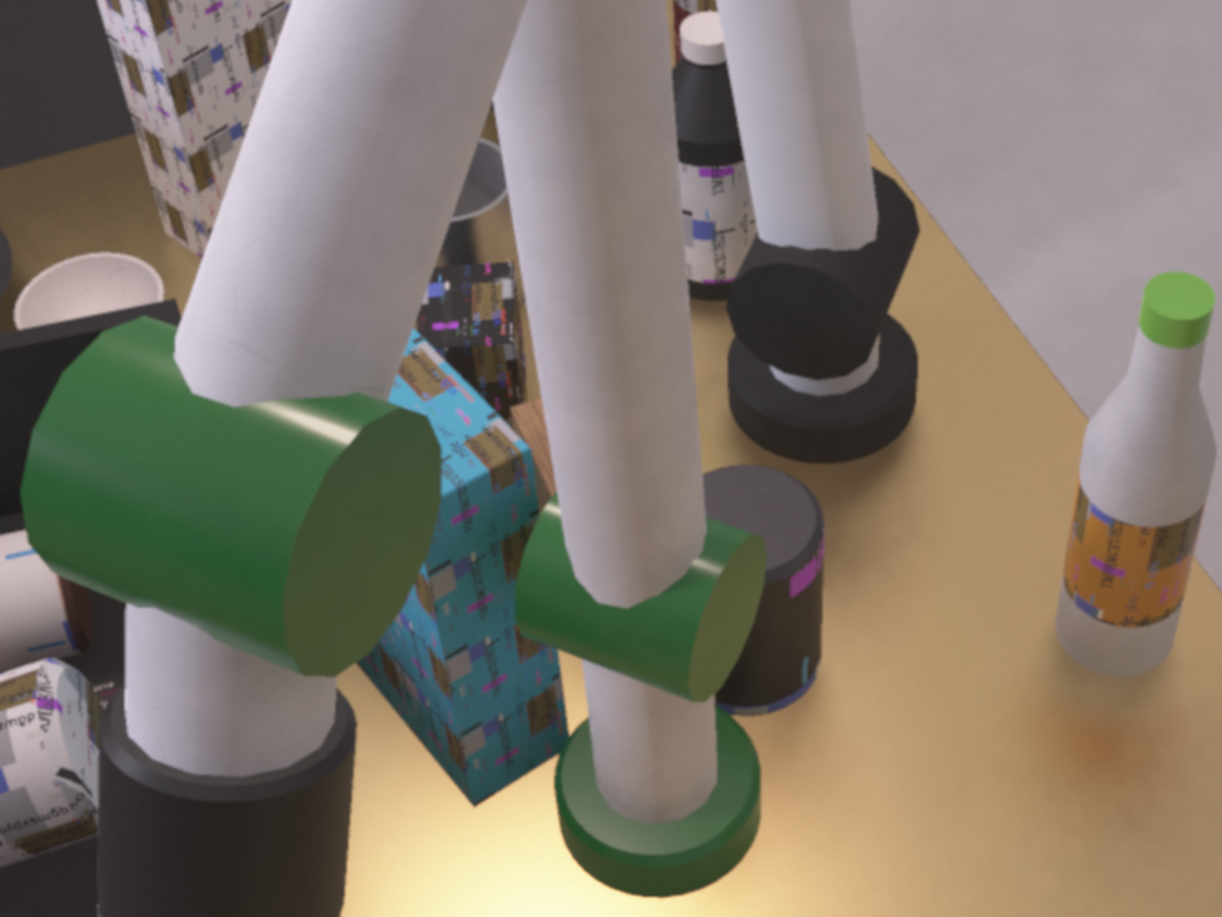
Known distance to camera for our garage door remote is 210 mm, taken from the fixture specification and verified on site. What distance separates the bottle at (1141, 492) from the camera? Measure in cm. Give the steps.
Real size ≈ 5.8 cm
Endpoints: (1081, 461), (1209, 486)
Size in pixels = √((1209 - 1081)² + (486 - 461)²) = 130 px
Focal length ≈ 2050 px
Depth = focal length × real size / size in pixels = 2050 × 5.8 / 130 = 91.5 cm
